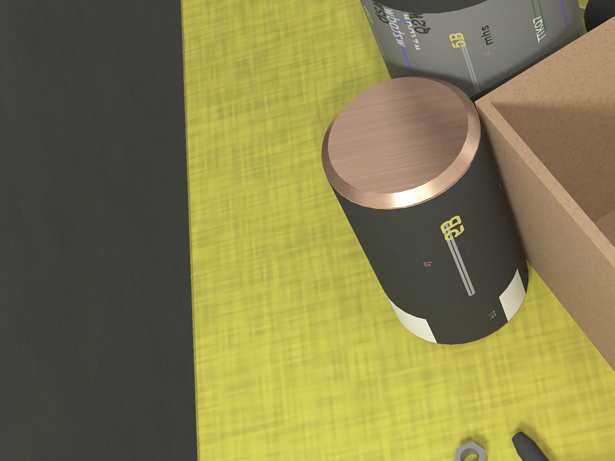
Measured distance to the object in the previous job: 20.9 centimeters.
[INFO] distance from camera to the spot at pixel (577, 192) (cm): 59.8
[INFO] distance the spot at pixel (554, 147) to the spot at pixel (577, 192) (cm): 3.9
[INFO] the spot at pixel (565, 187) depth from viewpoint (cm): 59.1
